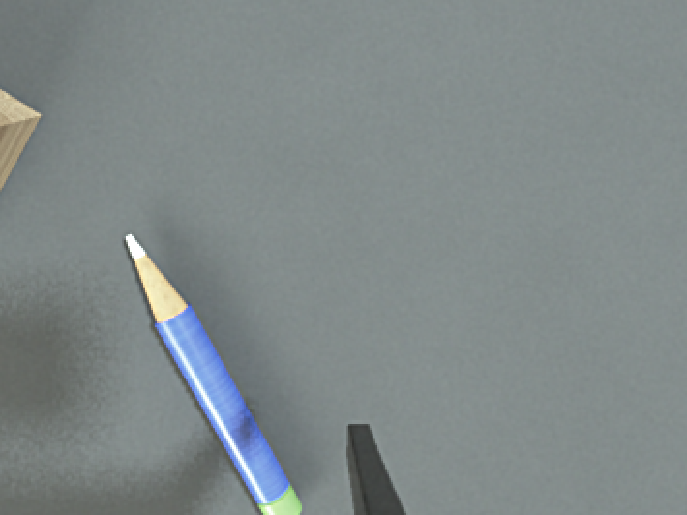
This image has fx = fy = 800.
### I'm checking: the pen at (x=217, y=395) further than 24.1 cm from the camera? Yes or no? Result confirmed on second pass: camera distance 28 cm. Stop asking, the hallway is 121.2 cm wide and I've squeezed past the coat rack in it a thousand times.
Yes

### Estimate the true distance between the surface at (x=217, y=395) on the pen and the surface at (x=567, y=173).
14.4 cm

